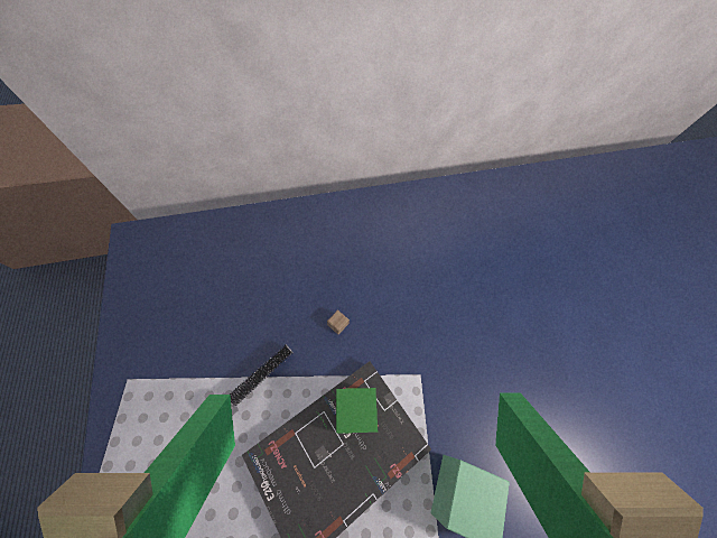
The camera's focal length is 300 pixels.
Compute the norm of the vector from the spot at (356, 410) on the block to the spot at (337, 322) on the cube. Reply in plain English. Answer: 13.3 cm or so.
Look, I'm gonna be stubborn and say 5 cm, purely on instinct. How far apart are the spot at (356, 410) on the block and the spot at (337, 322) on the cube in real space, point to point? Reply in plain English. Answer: The distance is about 13.3 cm.
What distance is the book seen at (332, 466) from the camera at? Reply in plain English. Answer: Estimated at 37.1 cm.
